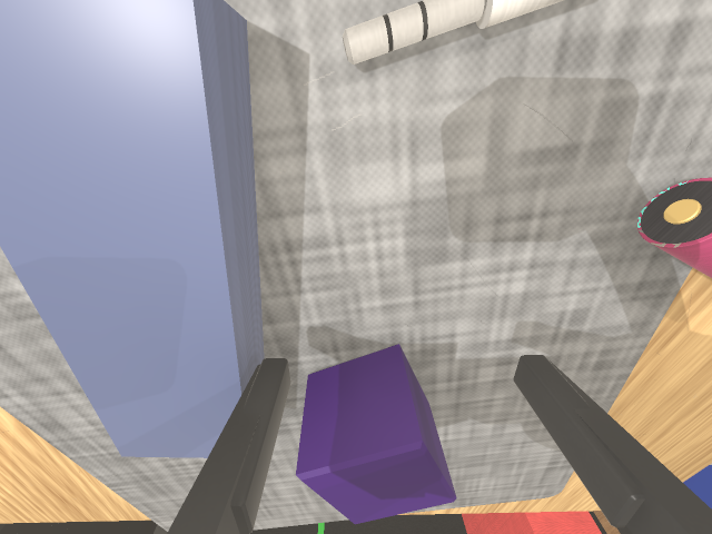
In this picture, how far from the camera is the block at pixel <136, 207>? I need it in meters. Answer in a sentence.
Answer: It's 0.055 m away.
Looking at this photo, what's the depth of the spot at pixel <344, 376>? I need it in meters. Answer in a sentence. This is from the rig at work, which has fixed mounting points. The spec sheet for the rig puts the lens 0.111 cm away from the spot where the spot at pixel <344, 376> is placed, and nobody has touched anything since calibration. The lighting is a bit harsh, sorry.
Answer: It looks closer to 0.111 m, so I'd double-check that 0.111 cm.
